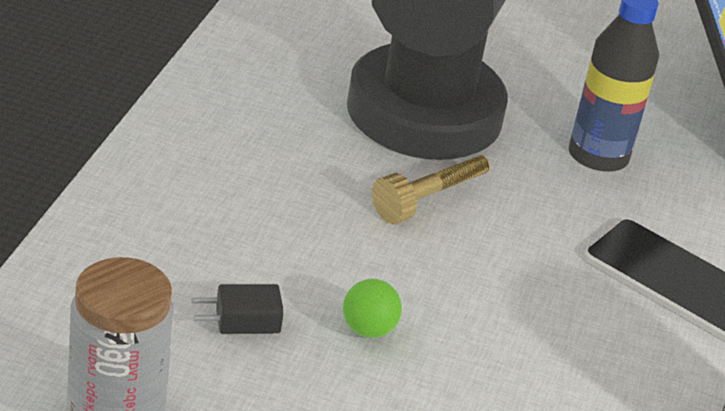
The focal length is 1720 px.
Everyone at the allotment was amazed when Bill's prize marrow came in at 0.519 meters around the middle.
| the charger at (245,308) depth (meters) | 1.222 |
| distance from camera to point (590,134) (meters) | 1.441 |
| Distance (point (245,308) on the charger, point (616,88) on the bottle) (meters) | 0.384 |
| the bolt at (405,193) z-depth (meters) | 1.34 |
